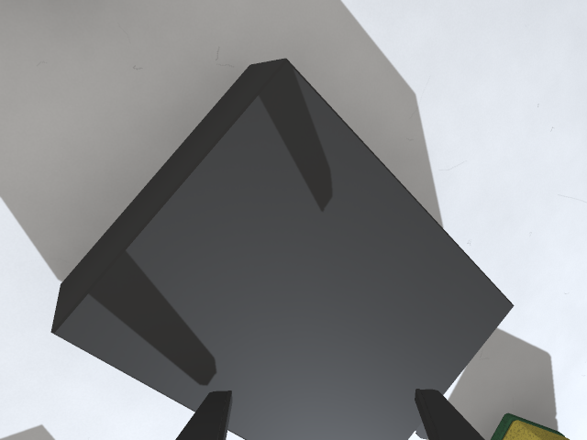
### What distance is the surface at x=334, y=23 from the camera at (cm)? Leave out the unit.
19.7

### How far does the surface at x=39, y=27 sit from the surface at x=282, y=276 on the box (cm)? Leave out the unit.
11.7

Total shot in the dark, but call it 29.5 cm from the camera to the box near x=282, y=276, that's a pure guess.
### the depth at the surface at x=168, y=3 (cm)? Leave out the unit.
17.3

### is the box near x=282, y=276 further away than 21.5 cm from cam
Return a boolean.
False

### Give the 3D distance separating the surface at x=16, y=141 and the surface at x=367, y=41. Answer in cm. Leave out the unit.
14.1

